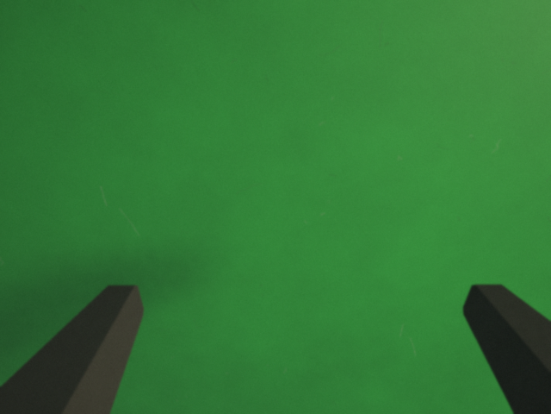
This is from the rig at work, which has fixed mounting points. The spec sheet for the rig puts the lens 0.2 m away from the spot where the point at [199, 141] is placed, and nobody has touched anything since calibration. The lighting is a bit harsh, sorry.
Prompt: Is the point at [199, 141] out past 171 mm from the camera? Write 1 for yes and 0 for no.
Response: 1

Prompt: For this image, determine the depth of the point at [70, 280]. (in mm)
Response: Approx. 260 mm.

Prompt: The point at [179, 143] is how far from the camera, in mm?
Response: Approx. 201 mm.

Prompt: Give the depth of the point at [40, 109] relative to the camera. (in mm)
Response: Approx. 194 mm.

